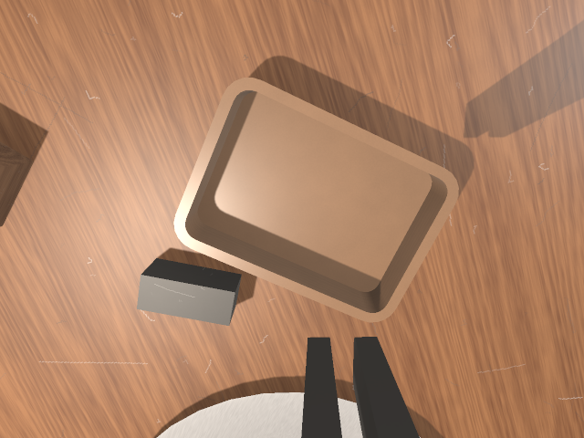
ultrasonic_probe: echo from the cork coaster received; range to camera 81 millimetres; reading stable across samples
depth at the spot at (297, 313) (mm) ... 276
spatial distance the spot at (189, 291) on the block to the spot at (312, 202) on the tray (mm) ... 88
